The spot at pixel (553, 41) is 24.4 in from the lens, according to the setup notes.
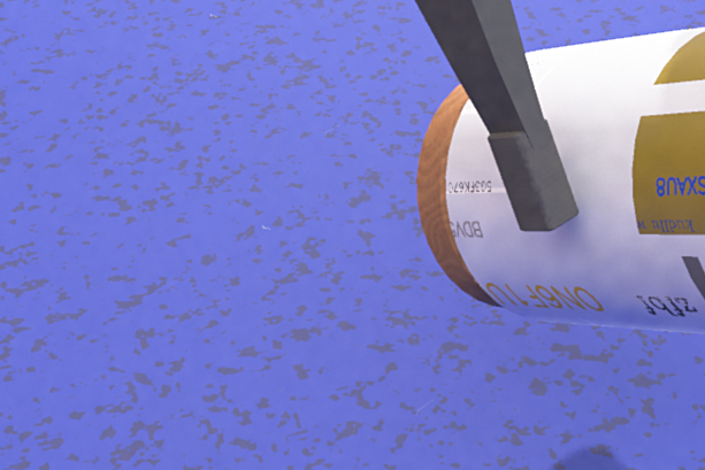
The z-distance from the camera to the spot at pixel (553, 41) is 24.4 in.
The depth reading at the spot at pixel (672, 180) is 13.2 in.
